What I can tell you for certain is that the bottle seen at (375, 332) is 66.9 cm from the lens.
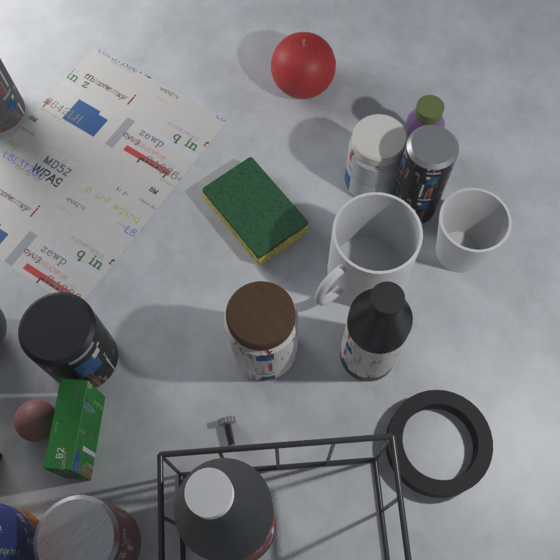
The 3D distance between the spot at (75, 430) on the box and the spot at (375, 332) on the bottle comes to 29.9 cm.
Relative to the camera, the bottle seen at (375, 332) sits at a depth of 66.9 cm.
